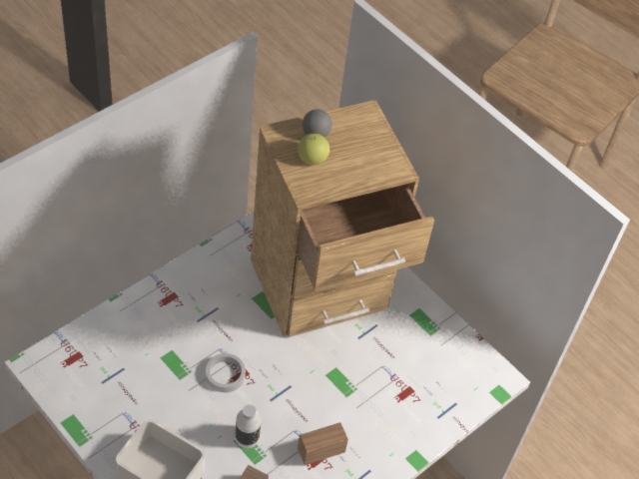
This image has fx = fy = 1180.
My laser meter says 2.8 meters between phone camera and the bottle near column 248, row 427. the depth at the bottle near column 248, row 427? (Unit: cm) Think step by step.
Distance from the camera ≈ 280.0 cm (from the question)
So the depth is 280.0 cm.
